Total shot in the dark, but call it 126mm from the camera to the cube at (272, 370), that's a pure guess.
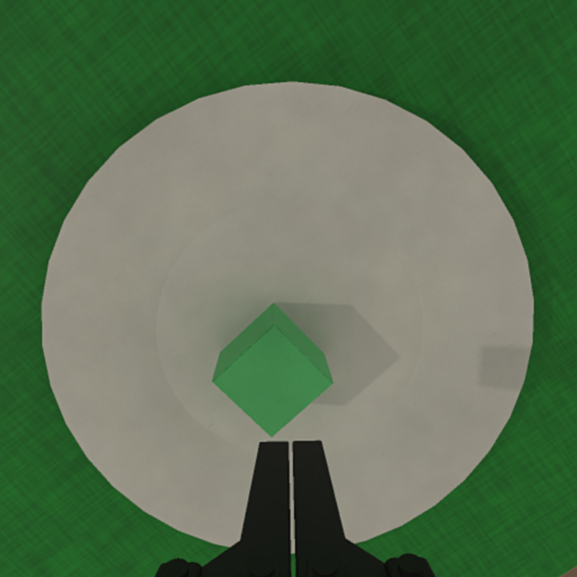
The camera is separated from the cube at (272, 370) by 196mm.
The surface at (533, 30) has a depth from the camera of 208mm.
